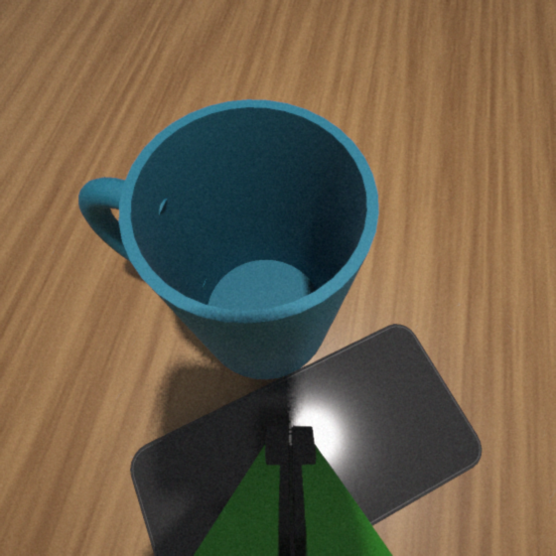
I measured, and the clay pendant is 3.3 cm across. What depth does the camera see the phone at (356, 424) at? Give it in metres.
About 0.174 m

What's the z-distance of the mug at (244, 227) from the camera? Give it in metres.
About 0.173 m

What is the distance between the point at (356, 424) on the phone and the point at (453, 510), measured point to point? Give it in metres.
About 0.056 m

